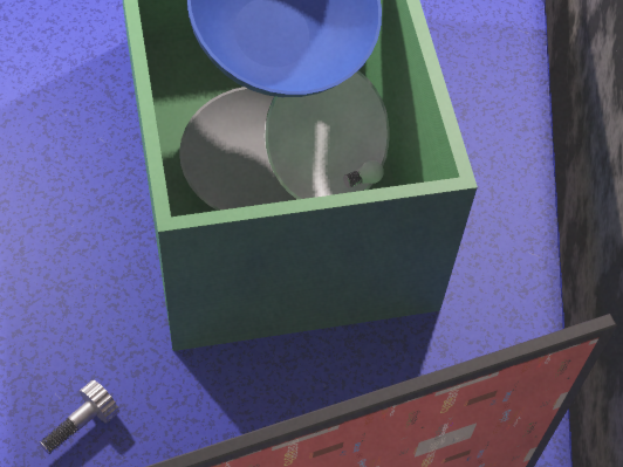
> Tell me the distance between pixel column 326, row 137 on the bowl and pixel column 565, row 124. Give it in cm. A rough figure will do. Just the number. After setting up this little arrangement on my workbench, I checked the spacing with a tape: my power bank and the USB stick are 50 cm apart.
34
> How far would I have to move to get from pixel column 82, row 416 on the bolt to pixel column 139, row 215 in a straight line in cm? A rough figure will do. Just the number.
23
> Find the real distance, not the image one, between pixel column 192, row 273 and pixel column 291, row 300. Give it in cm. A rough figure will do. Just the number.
12
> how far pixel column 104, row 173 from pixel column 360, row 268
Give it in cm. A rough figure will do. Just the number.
32
